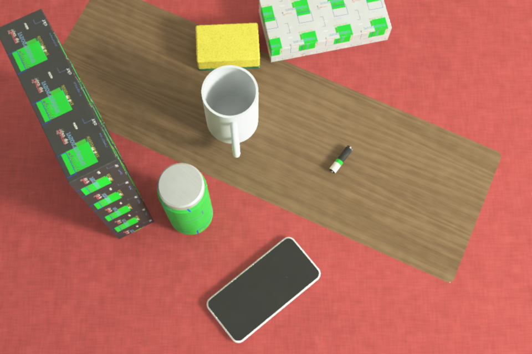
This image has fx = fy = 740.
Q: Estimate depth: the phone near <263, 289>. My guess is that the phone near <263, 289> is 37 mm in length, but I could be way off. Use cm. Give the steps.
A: True size ~ 14.9 cm
Edges: (220, 324), (306, 253)
Size in pixels = sqrt((306 - 220)**2 + (324 - 253)**2) = 112 px
Distance = focal length * true size / size in pixels = 740 * 14.9 / 112 = 98.4 cm
